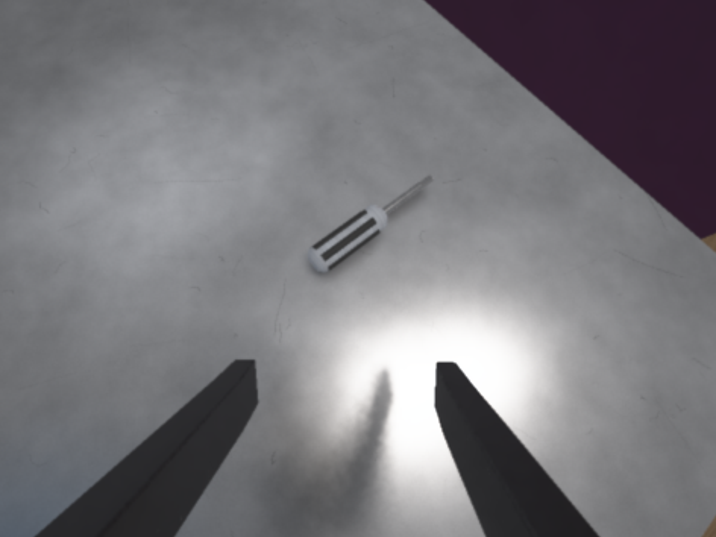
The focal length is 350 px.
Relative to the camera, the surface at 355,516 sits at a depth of 18 centimeters.
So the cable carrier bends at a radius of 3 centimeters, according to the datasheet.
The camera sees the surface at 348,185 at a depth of 24 centimeters.
